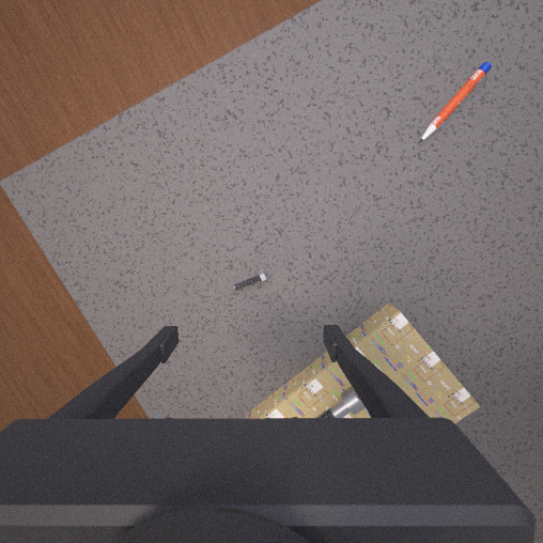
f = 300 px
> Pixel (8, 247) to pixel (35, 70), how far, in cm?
I get 64.1 centimeters.
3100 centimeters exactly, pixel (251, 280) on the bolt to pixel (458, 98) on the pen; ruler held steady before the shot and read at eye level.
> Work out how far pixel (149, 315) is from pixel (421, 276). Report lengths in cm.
About 31.2 centimeters apart.
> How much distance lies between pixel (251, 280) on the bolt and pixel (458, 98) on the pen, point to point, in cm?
About 26.6 centimeters, going by the photo. Is 3100 centimeters a typo?
